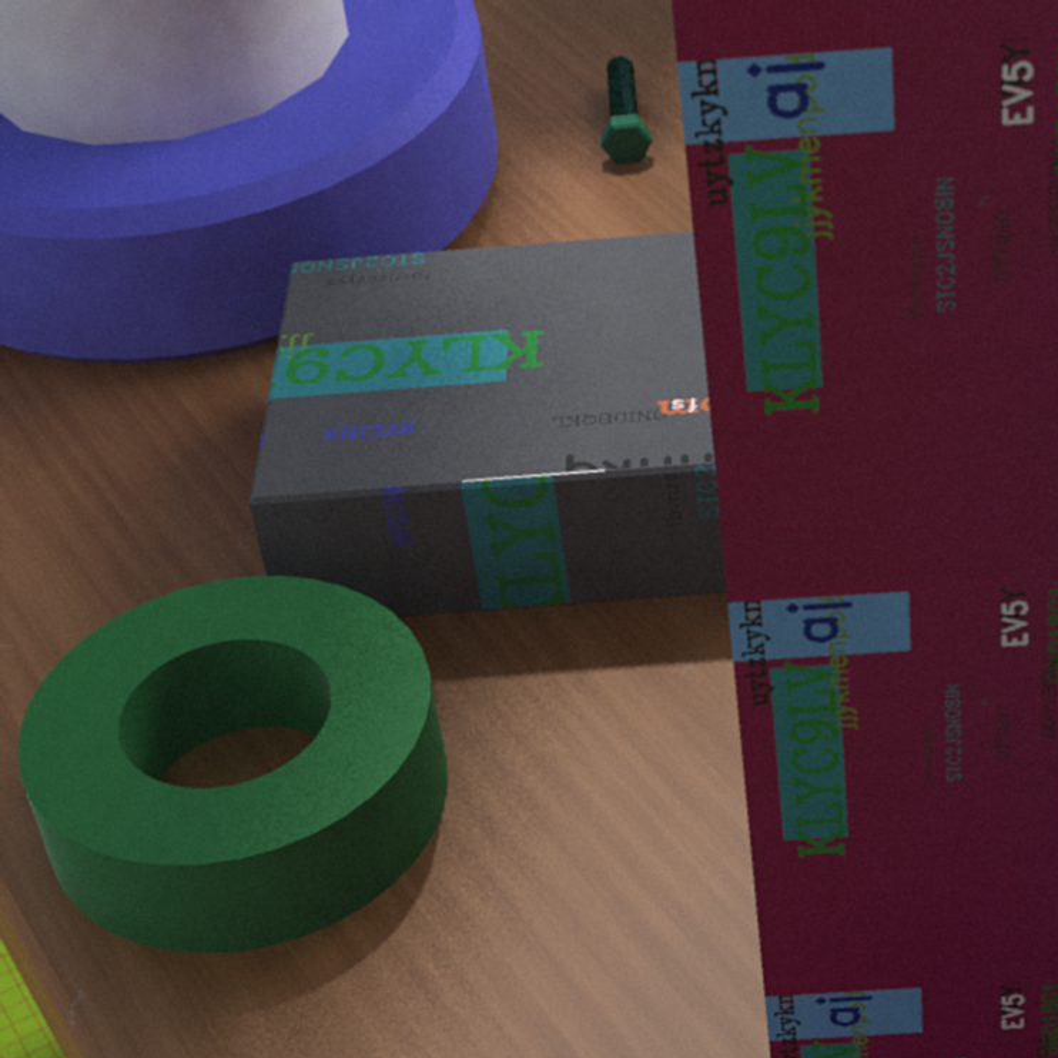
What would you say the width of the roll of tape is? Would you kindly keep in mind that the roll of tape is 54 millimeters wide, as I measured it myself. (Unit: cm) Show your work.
Actual span ≈ 5.4 cm (given)
No estimate is needed, so the answer is 5.4 cm.
